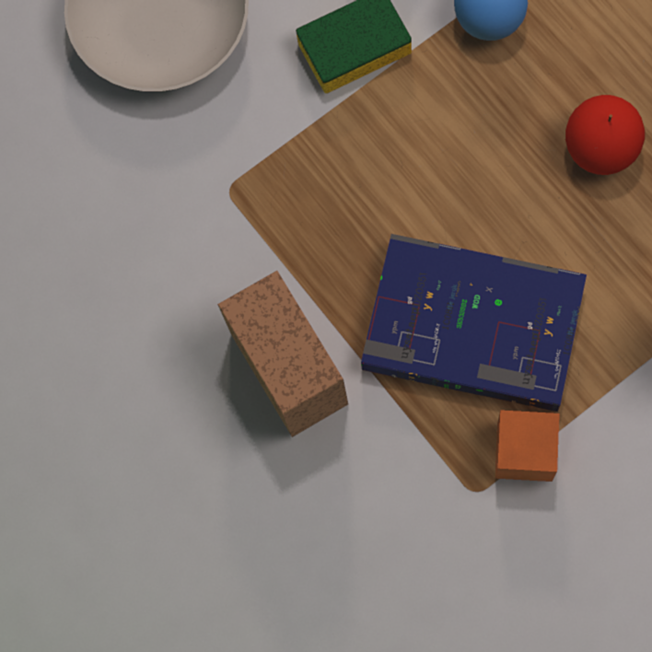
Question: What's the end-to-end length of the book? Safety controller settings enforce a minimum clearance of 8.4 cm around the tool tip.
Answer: I make the book about 17 cm.

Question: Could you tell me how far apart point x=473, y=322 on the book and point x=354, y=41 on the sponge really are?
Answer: Approximately 28 cm.

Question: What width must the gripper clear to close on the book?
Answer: Probably around 12 cm.

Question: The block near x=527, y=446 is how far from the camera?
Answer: Depth: 128 cm.

